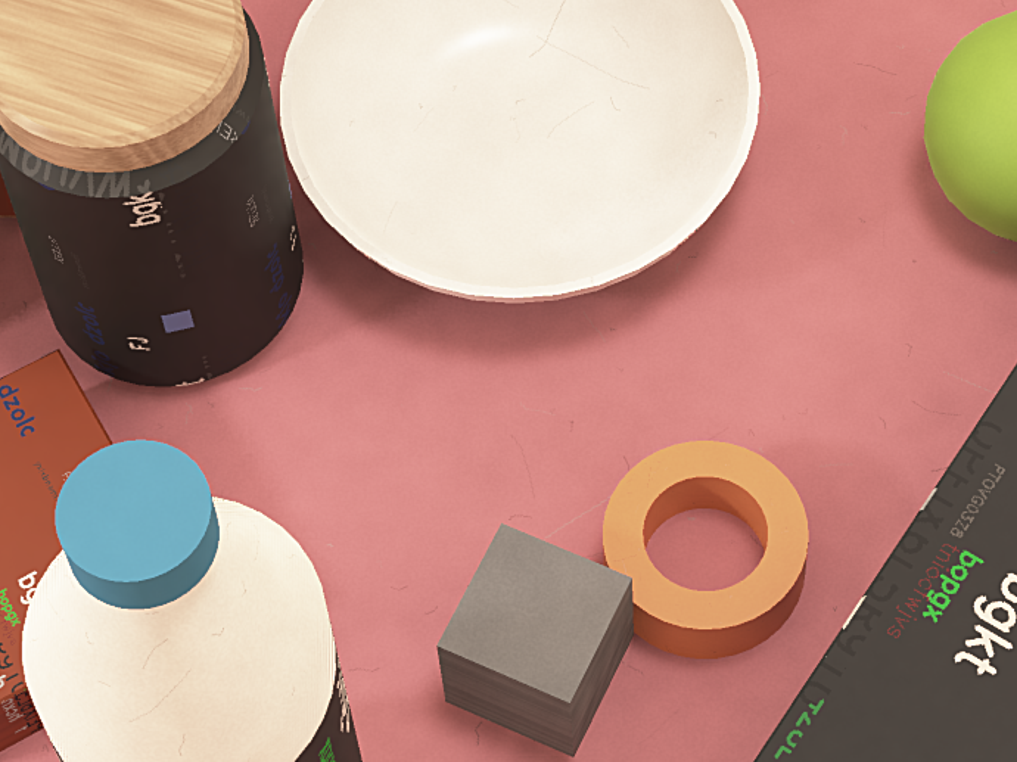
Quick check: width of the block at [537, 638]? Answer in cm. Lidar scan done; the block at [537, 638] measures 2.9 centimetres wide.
2.9 centimeters

